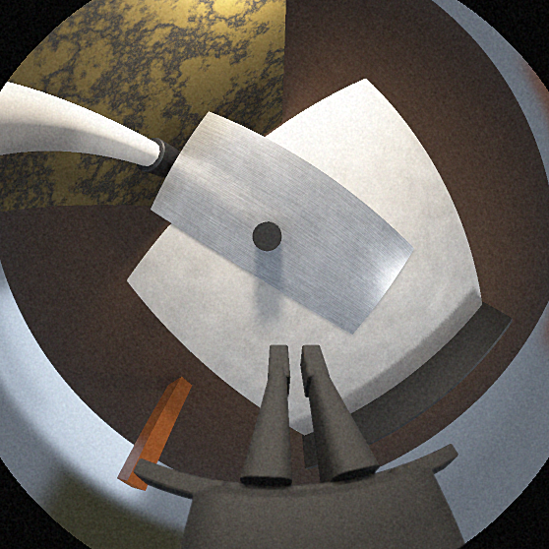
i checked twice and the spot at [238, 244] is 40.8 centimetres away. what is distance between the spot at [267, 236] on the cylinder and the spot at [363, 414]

61.9 centimetres

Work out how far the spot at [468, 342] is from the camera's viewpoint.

40.4 centimetres

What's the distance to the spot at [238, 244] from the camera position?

40.8 centimetres

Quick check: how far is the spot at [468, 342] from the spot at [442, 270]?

27.2 centimetres

